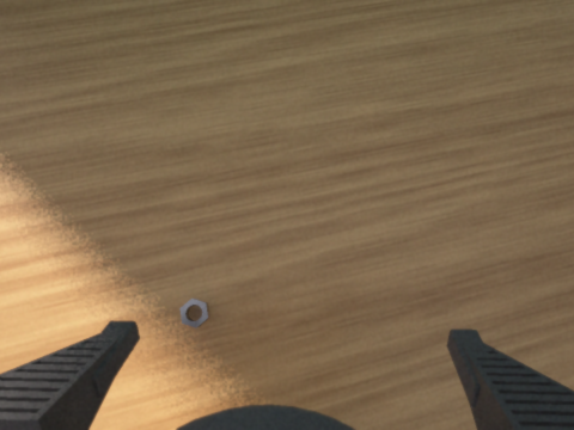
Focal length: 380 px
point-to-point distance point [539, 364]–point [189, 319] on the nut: 18.8 cm
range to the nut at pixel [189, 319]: 19.7 cm
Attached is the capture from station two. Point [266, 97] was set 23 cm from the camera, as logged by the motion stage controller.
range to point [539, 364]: 19.3 cm
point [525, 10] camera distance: 24.5 cm
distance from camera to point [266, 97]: 23 cm
